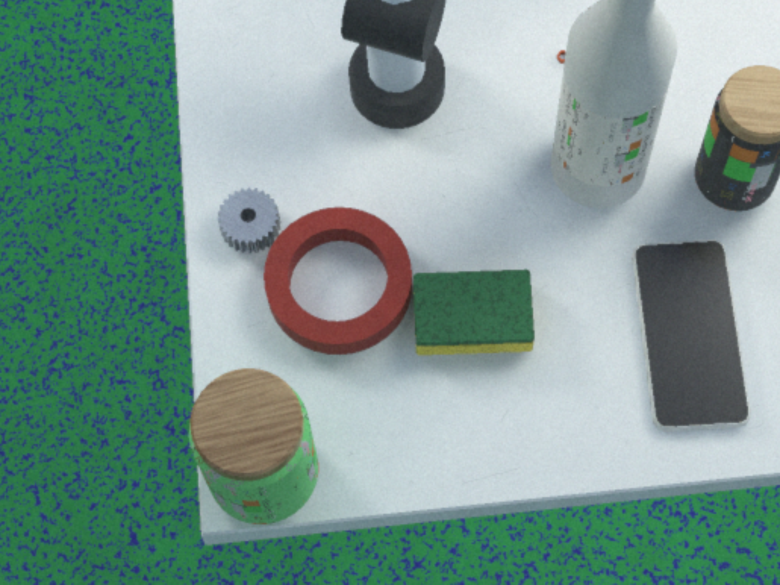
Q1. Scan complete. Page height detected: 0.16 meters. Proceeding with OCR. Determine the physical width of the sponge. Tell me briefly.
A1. I'd say 0.061 meters.

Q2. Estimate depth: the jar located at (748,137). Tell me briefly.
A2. About 1.189 meters from the camera.

